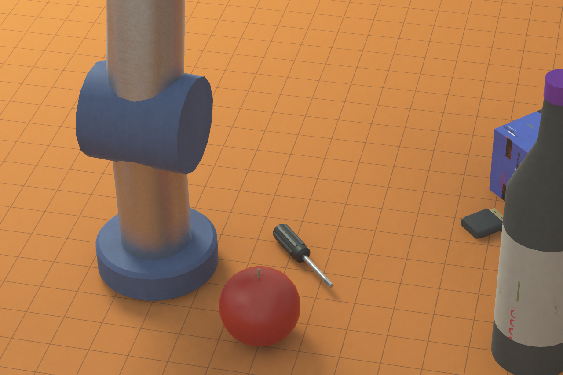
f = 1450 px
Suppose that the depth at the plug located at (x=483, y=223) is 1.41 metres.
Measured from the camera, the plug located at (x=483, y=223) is 1.41 metres away.
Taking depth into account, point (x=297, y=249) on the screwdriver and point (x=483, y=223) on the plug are 0.19 metres apart.
